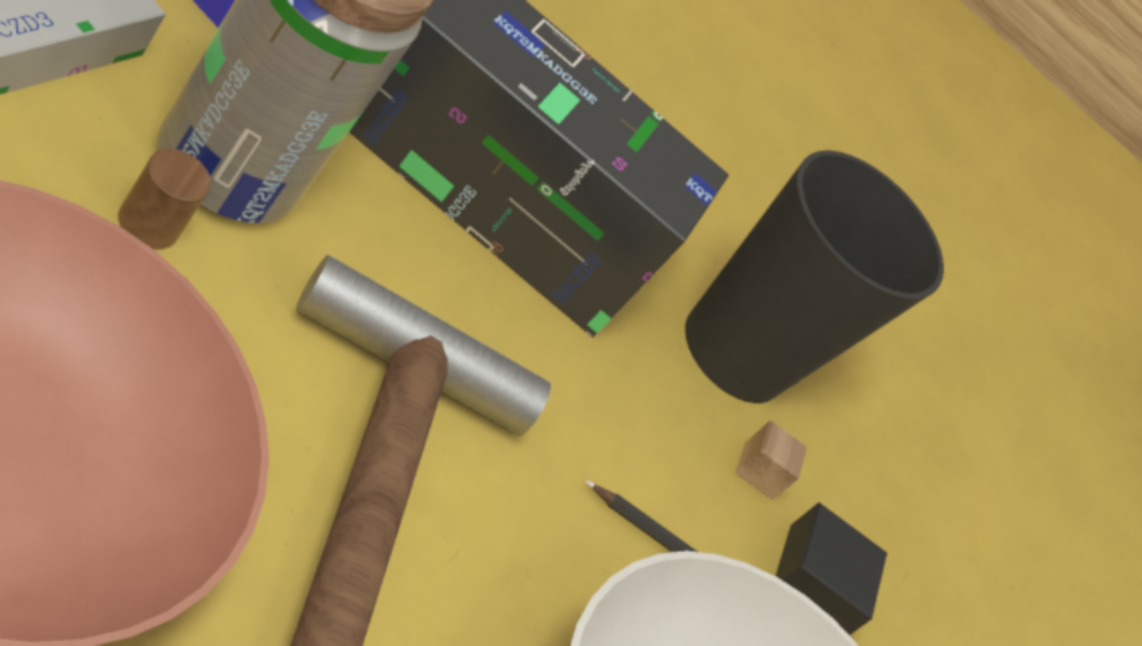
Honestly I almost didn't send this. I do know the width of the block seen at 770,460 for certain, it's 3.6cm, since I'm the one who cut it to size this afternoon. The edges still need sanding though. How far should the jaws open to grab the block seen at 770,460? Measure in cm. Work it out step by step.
True size = 3.6 cm, as given
There's nothing to calculate: the width is 3.6 cm.
